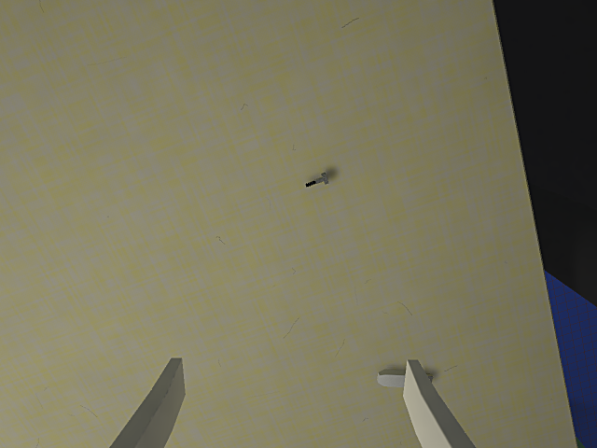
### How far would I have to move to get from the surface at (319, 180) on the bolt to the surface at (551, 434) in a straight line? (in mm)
around 370 mm

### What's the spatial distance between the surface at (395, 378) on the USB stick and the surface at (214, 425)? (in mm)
around 188 mm

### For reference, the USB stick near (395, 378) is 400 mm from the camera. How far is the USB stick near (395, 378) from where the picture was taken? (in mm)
400 mm

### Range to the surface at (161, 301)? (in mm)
around 378 mm

